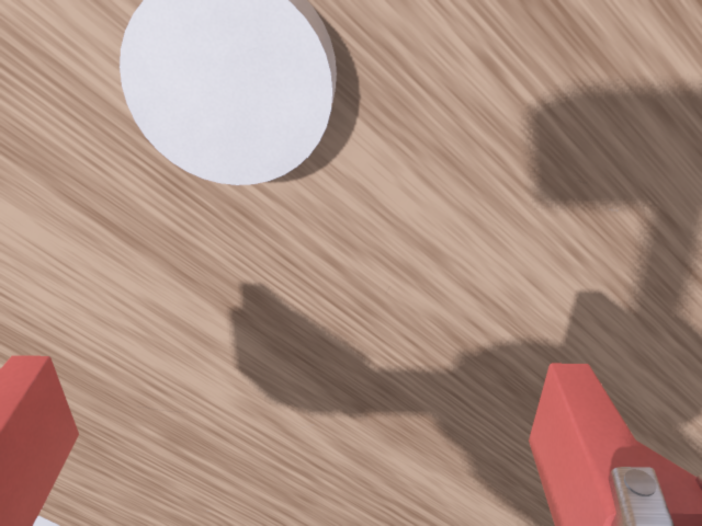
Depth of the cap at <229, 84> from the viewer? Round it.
about 14 centimetres
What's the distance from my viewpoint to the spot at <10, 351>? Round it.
about 22 centimetres
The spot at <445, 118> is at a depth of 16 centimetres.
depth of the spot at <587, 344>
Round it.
about 20 centimetres
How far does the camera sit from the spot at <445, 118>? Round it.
16 centimetres
